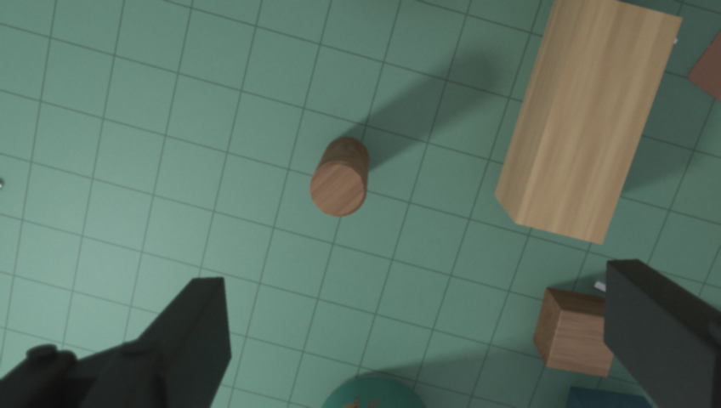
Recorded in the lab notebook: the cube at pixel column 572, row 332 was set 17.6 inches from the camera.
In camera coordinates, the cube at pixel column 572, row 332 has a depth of 17.6 inches.
